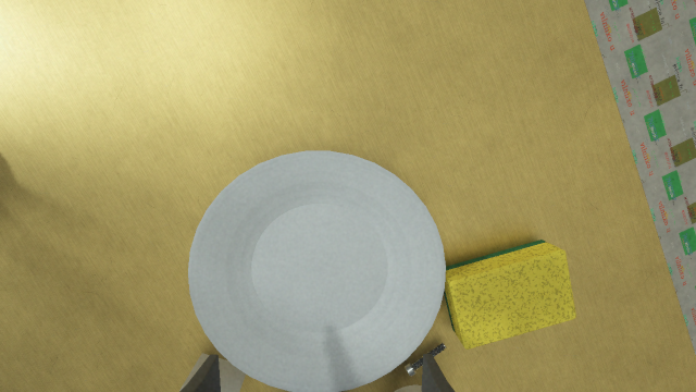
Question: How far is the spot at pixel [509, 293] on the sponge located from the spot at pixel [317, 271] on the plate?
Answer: 15 centimetres

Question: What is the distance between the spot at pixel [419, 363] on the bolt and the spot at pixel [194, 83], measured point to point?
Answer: 29 centimetres

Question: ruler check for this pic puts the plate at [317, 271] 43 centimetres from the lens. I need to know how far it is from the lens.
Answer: 43 centimetres

